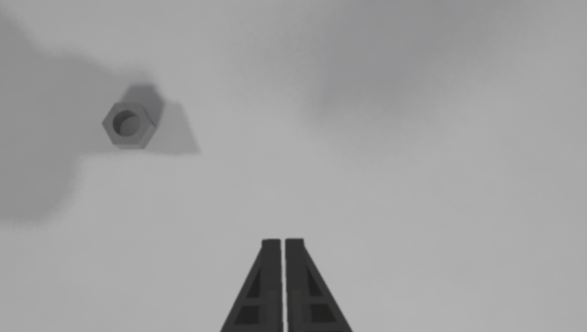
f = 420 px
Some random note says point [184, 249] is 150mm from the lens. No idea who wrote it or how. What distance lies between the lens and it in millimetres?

187mm

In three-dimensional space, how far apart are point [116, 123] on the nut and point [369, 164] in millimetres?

119mm

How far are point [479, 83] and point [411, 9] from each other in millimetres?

50mm

